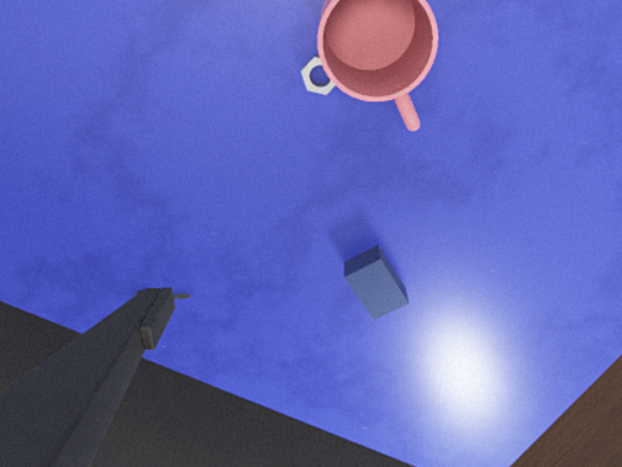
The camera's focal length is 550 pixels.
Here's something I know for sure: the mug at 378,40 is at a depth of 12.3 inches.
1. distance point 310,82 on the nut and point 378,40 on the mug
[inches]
1.8 inches
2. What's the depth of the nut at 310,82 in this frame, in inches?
12.5 inches
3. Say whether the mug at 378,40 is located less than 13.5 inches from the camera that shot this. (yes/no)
Yes
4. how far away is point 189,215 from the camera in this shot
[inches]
14.8 inches
